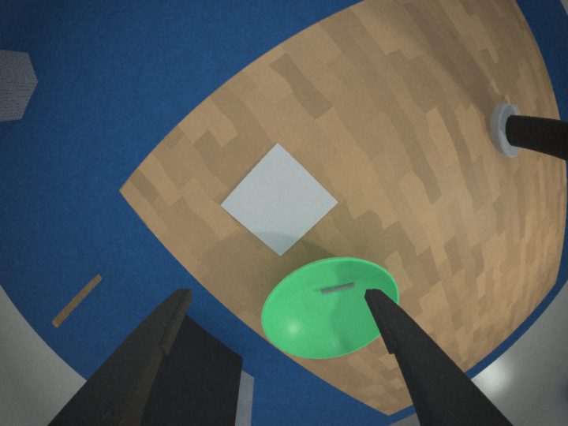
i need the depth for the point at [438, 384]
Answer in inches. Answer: 2 inches
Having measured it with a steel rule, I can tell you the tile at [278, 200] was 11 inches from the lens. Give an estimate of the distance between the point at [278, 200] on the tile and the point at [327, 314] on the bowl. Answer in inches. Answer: 8 inches
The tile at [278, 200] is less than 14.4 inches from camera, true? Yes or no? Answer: Yes
